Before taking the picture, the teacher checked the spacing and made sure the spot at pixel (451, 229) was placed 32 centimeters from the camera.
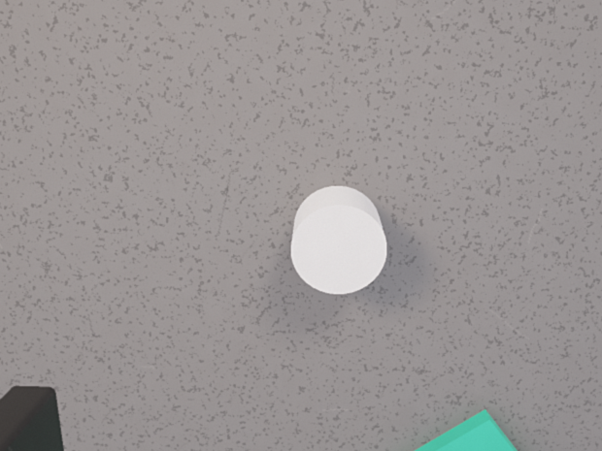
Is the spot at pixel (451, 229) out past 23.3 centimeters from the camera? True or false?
true

